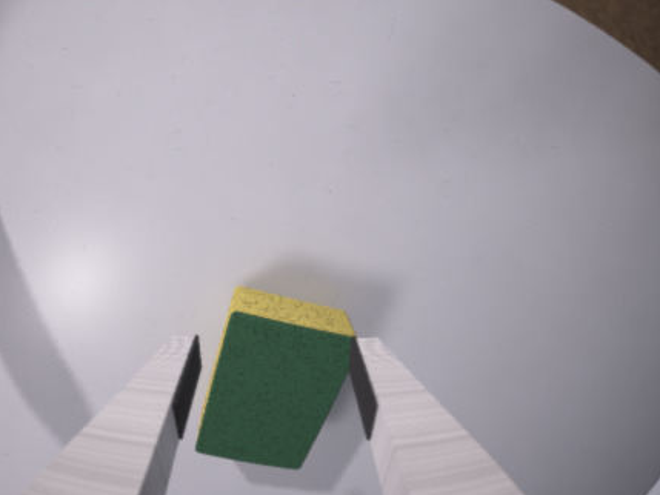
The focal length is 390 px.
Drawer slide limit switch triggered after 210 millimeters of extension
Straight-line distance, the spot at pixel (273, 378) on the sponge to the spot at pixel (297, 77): 162 millimeters.
